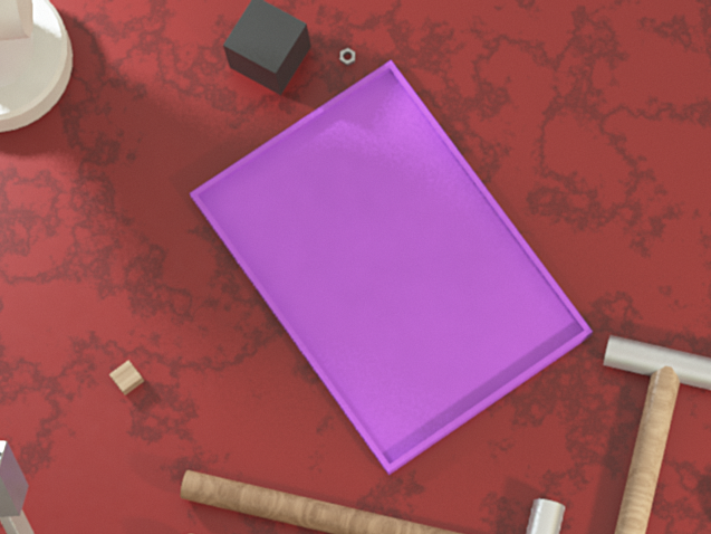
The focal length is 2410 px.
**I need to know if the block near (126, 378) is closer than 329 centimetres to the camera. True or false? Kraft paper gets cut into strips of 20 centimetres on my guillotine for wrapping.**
true

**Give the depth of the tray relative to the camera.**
211 centimetres

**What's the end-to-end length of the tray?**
31 centimetres

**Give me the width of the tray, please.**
22 centimetres

